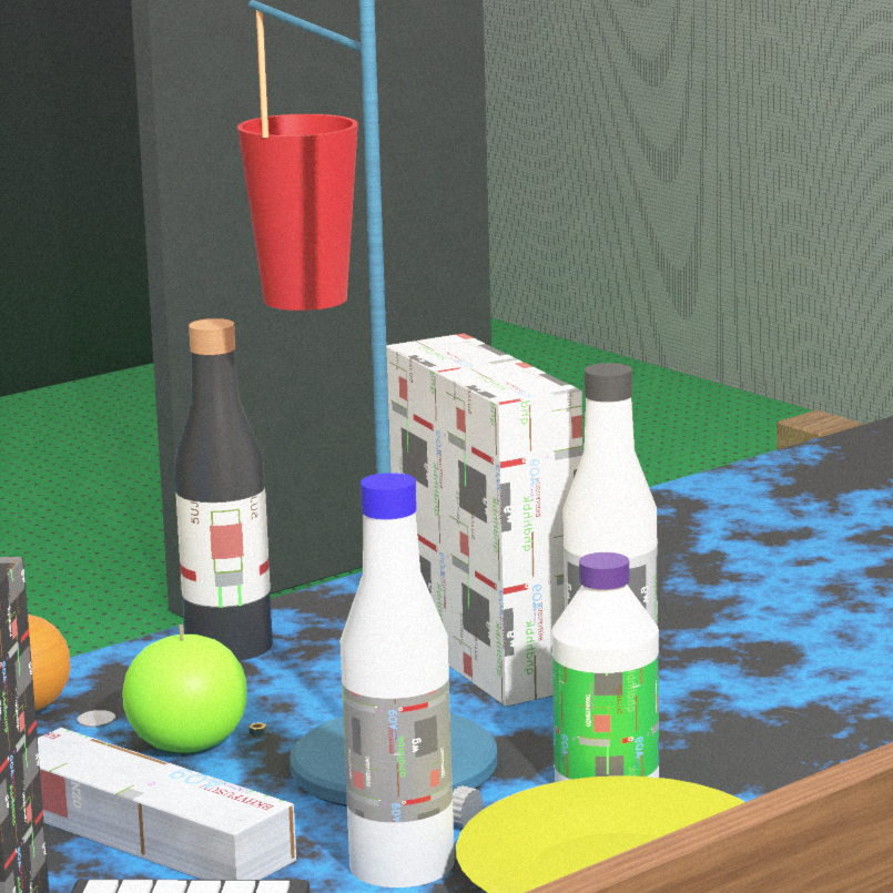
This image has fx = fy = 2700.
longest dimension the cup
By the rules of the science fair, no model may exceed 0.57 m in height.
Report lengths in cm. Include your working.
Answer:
Distance from the camera ≈ 171.3 cm
Edges: (297, 114), (297, 310)
Apparent size = 310 - 114 = 196 px
Actual size = distance from the camera · apparent size / focal length = 171.3 · 196 / 2700 = 12.4 cm
